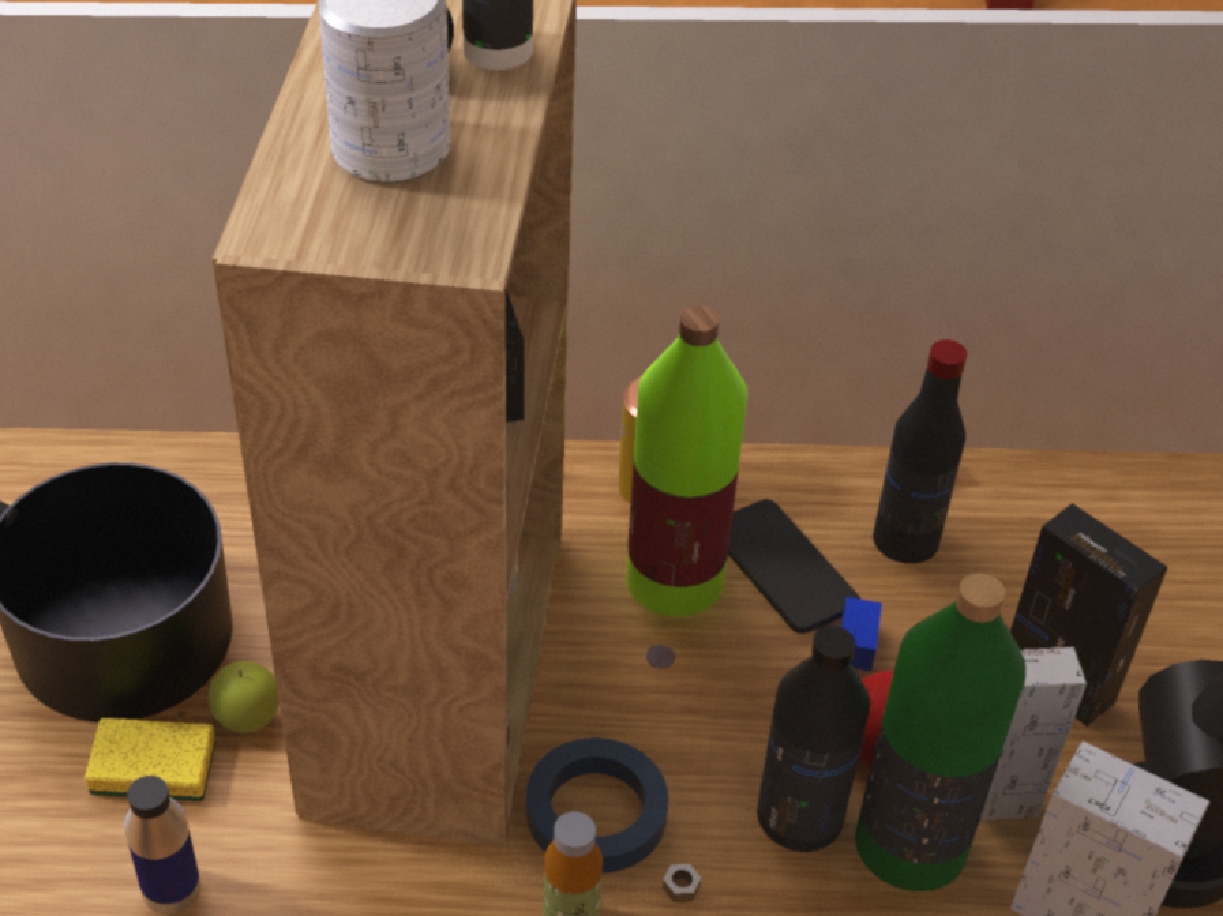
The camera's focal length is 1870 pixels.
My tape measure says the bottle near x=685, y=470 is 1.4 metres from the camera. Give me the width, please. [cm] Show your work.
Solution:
Depth ≈ 140.0 cm (from the question)
Edge pixels: (634, 456), (738, 465)
Apparent span = √((738 − 634)² + (465 − 456)²) = 104 px
Actual span = depth × apparent span ÷ focal length = 140.0 × 104 ÷ 1870 = 7.8 cm
